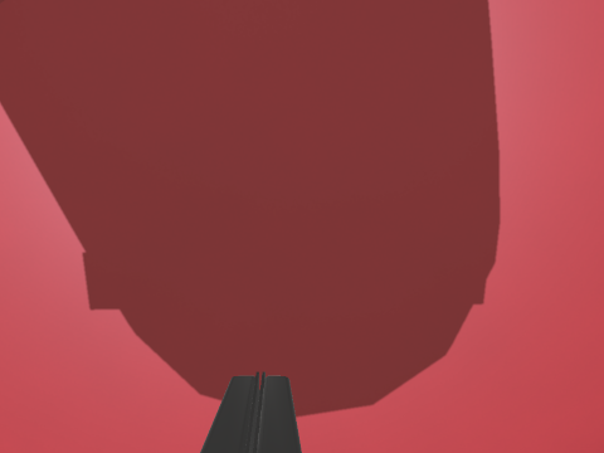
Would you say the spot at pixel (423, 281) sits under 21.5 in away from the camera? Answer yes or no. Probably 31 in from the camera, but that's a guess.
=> Yes
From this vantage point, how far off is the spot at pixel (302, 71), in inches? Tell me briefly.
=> The depth of the spot at pixel (302, 71) is 6.3 in.
